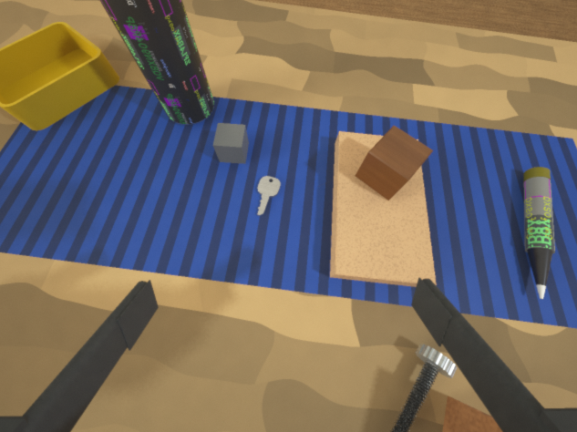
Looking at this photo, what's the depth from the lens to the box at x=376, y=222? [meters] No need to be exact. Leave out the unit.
0.2
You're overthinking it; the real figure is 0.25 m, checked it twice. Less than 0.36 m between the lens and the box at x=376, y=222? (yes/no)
yes
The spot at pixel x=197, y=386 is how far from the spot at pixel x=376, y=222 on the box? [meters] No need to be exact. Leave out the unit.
0.23
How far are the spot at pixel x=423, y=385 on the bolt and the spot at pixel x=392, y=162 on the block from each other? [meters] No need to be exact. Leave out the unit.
0.2
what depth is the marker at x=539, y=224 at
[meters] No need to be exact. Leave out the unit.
0.26
